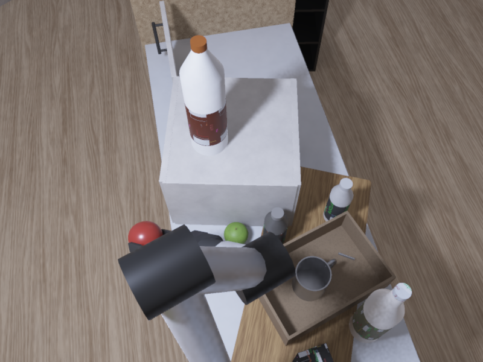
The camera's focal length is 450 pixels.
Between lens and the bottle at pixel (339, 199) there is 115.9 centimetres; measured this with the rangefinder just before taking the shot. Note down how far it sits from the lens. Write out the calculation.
Depth ≈ 115.9 cm (as stated)
No estimate is needed, so the answer is 115.9 cm.
